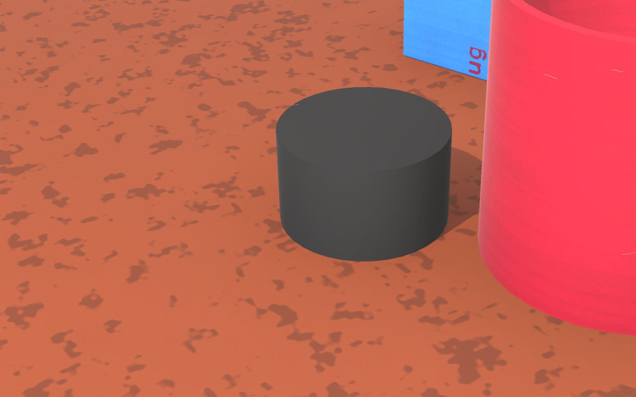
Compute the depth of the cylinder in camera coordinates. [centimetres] 30.6
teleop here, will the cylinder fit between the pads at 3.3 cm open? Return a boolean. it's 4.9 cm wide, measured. False
